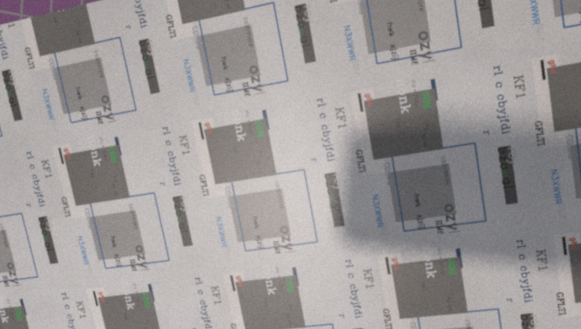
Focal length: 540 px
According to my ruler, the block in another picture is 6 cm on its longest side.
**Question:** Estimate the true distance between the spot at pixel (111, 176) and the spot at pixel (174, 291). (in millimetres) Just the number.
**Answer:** 50

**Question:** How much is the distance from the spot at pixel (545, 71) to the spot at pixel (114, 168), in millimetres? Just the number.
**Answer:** 154

